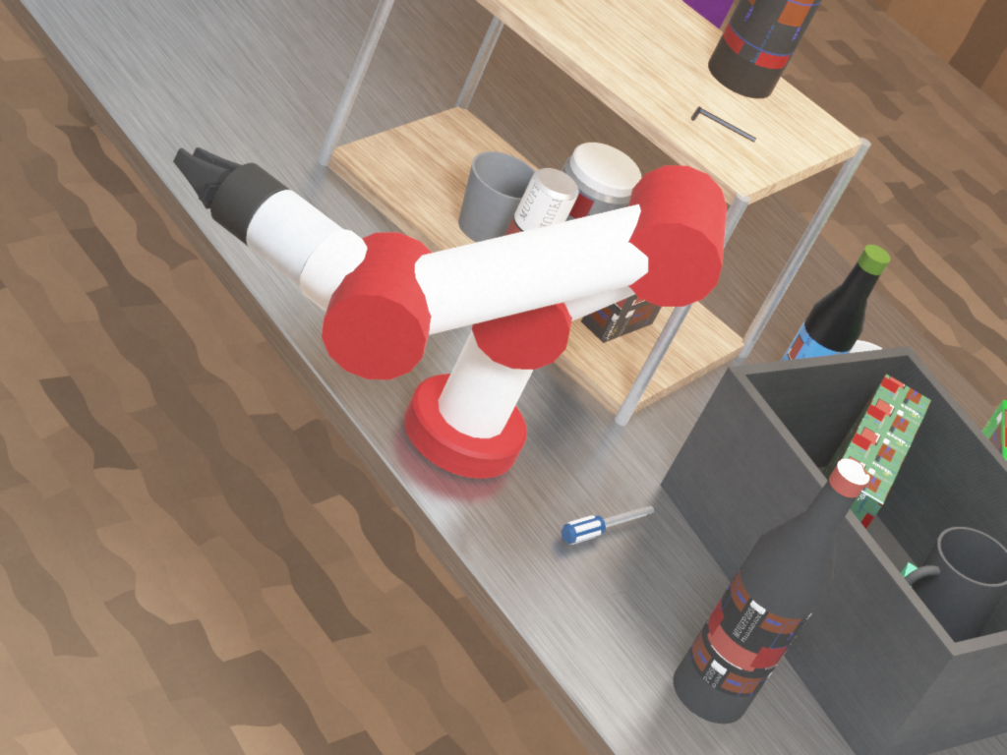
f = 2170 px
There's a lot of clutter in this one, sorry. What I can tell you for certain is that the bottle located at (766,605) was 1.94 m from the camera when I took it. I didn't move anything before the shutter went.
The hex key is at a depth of 2.23 m.
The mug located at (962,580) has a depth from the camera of 2.06 m.
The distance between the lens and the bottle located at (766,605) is 1.94 m.
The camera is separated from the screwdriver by 2.15 m.
